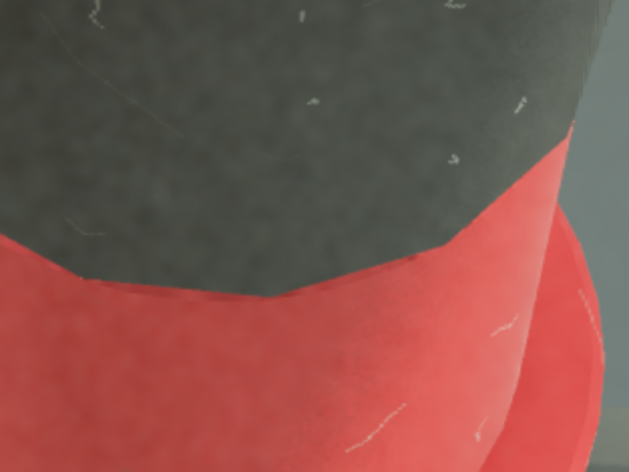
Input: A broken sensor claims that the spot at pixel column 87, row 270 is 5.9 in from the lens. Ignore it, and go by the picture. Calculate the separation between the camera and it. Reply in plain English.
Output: About 9.3 in.
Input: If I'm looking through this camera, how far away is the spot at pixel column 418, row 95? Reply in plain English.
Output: The depth is 8.7 in.
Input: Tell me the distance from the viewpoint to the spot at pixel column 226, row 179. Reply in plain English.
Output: About 8.8 in.
